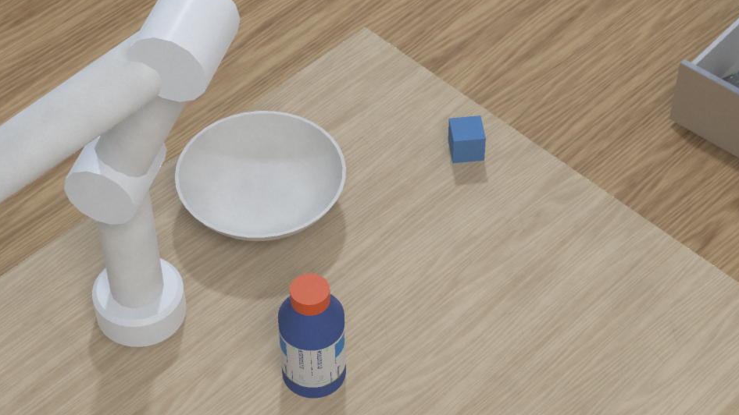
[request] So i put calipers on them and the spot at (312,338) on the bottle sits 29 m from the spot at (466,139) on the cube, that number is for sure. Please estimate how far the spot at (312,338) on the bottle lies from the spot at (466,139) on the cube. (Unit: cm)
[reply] I think there's been a mix-up: it looks like 28.6 centimeters, not 29 m.
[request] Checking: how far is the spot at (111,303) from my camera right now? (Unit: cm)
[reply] About 133.2 centimeters.
